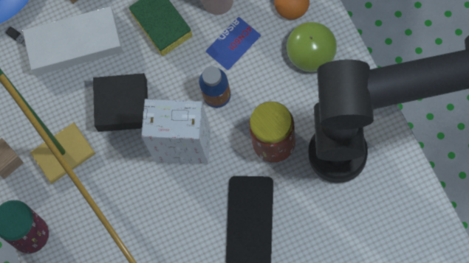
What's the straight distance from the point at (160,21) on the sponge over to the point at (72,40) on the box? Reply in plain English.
They're about 0.16 m apart.

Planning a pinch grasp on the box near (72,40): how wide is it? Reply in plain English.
Looks like 0.08 m.

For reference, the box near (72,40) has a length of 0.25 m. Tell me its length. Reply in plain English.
It's 0.25 m long.

